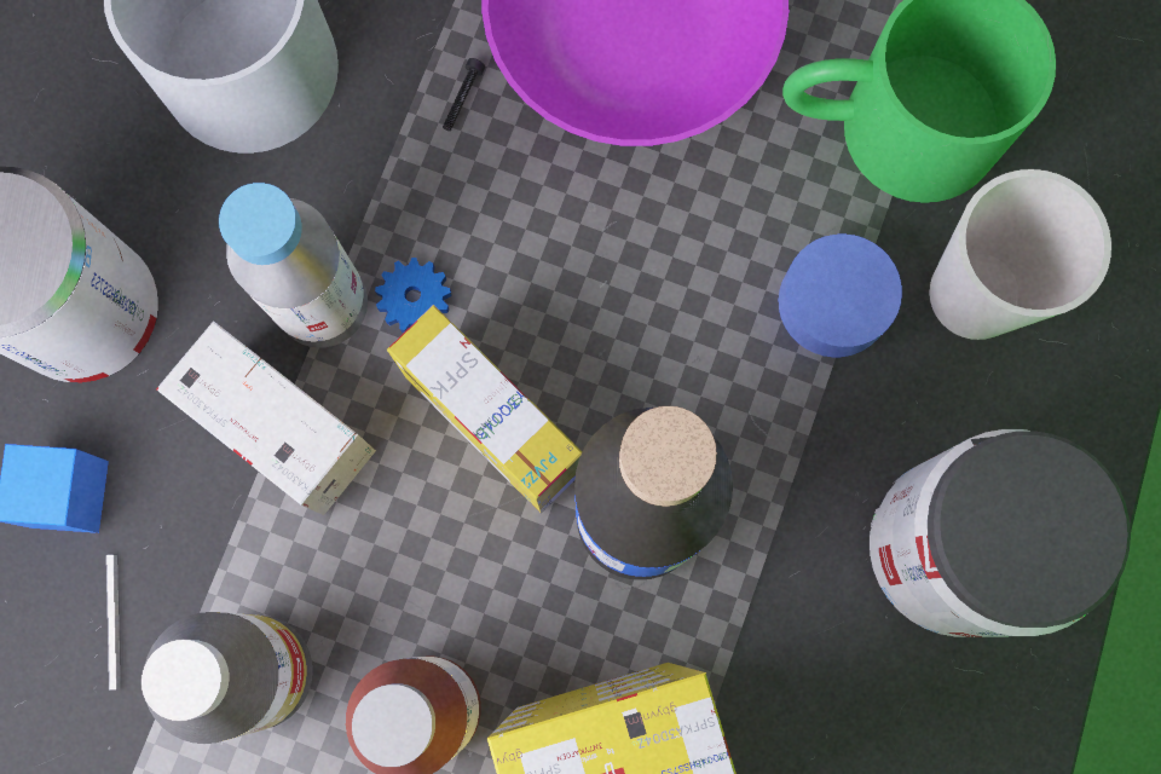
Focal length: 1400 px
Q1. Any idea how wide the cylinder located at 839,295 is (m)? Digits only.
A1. 0.059

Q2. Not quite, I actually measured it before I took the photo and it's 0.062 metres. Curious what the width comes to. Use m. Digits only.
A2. 0.062

